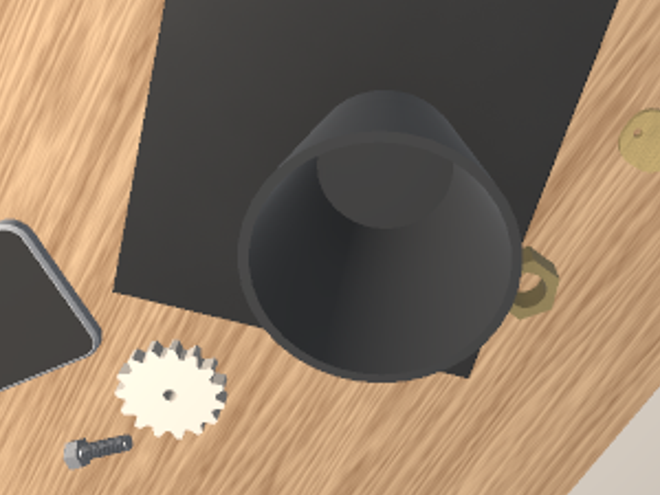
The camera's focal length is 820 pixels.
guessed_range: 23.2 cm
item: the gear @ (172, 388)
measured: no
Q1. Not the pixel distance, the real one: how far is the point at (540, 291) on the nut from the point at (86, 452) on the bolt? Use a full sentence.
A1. Measured in 3D, the distance from the point at (540, 291) on the nut to the point at (86, 452) on the bolt is 22.6 cm.

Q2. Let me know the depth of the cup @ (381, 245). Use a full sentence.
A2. The camera sees the cup @ (381, 245) at a depth of 28.8 cm.

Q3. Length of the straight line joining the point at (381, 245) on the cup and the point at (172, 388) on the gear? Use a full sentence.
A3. A straight line from the point at (381, 245) on the cup to the point at (172, 388) on the gear would be 14.8 cm long.

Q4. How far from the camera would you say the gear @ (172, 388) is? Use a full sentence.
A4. The gear @ (172, 388) has a depth from the camera of 38.8 cm.

